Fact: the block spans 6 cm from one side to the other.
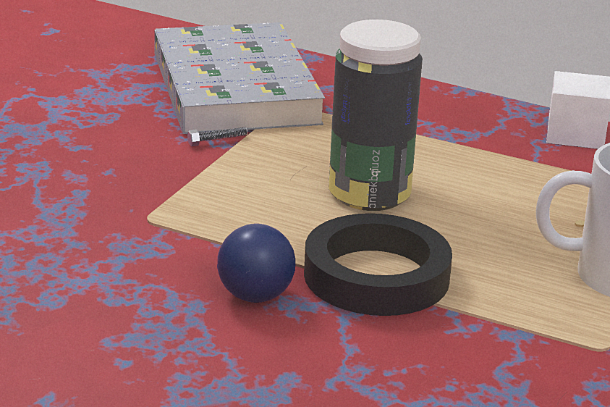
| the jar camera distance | 133 cm |
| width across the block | 6 cm |
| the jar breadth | 8 cm |
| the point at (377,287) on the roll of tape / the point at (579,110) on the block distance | 41 cm |
